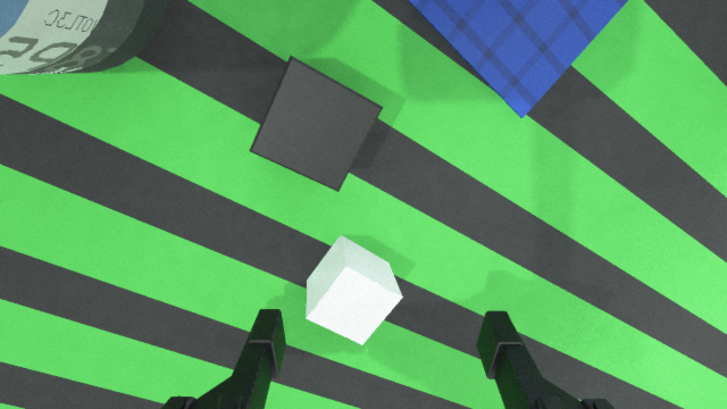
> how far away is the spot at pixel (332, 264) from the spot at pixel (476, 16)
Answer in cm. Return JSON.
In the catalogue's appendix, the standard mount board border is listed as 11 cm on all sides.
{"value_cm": 10.5}
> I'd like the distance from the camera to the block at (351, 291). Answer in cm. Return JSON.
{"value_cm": 12.5}
